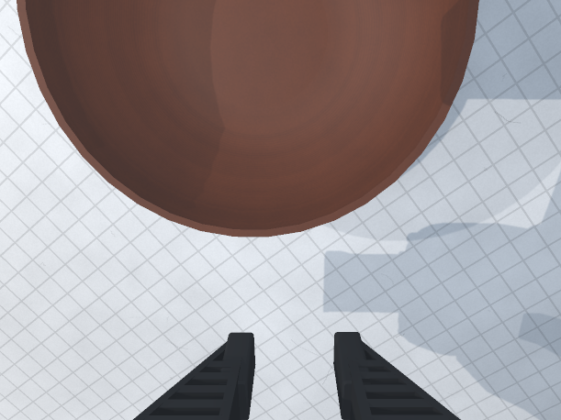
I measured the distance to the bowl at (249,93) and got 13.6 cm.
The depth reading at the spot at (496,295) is 15.6 cm.
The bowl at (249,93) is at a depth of 13.6 cm.
